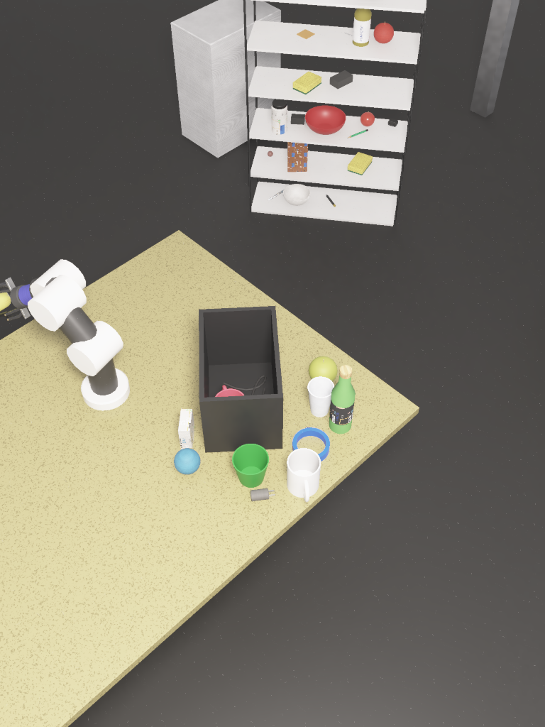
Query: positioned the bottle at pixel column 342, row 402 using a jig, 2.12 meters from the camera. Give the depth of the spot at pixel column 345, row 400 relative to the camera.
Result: 2.12 meters
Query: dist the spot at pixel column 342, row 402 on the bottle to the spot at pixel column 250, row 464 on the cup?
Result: 0.29 meters
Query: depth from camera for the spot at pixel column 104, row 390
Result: 2.25 meters
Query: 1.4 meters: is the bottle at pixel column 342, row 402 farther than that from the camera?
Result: Yes
